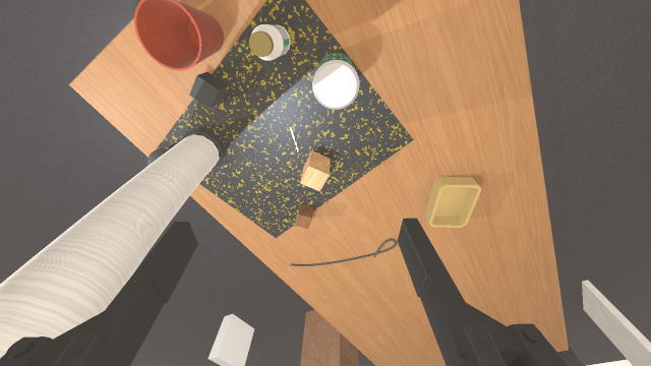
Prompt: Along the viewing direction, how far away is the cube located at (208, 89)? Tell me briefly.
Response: Somewhere near 421 mm.

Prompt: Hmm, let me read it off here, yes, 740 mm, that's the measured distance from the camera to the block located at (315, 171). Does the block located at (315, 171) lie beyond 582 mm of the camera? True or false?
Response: True

